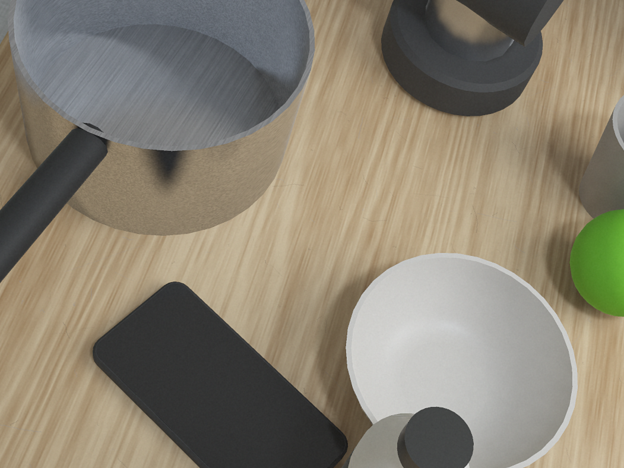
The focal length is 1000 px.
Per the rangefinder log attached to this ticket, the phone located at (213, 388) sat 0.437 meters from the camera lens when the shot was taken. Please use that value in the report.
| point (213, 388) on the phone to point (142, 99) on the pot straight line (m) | 0.16 |
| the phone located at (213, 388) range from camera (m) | 0.437 |
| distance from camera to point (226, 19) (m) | 0.522 |
